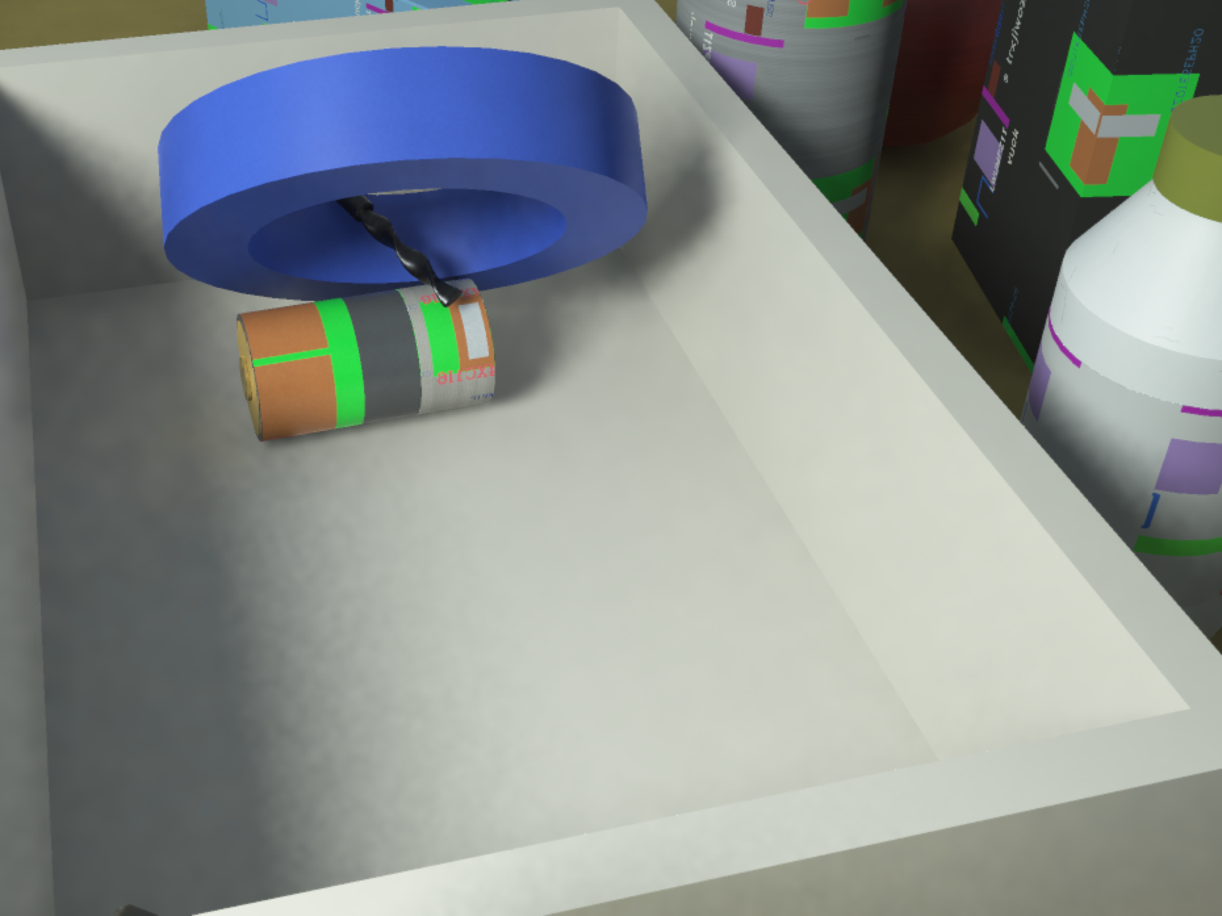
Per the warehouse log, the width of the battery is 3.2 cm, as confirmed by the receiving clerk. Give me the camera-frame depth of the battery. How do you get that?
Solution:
Real size = 3.2 cm (as stated)
Edge pixels: (356, 296), (377, 421)
Size in pixels = sqrt((377 - 356)^2 + (421 - 296)^2) = 127 px
Focal length: about 1570 px
Depth = focal length * real size / size in pixels = 1570 * 3.2 / 127 = 39.6 cm
